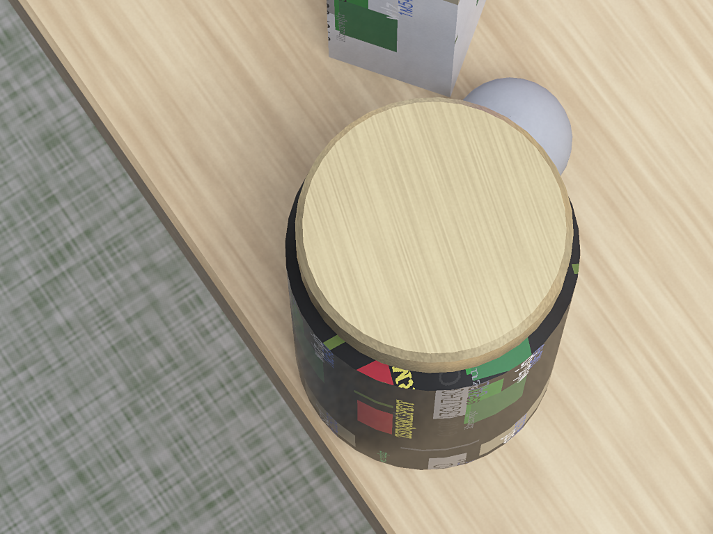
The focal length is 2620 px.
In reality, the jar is 7.9 centimetres wide.
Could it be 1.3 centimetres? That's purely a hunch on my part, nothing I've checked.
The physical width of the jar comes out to 7.9 centimetres.
